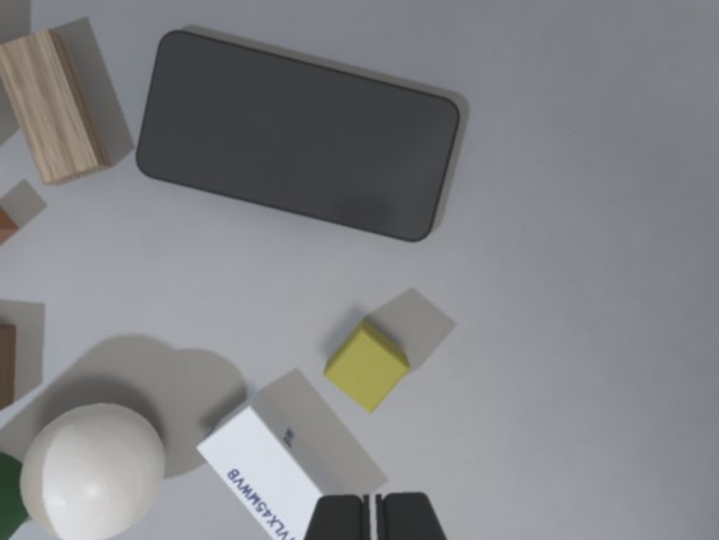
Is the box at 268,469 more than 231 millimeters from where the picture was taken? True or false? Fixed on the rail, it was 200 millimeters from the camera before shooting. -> false
